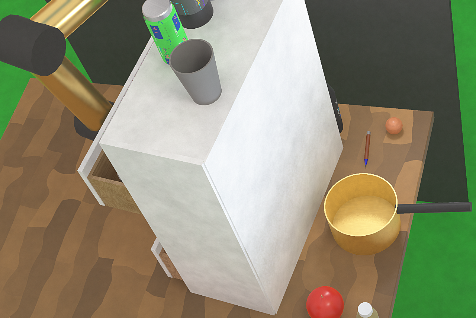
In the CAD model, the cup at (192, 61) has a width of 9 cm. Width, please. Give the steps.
Physical span = 9.0 cm (given)
No estimate is needed, so the answer is 9.0 cm.
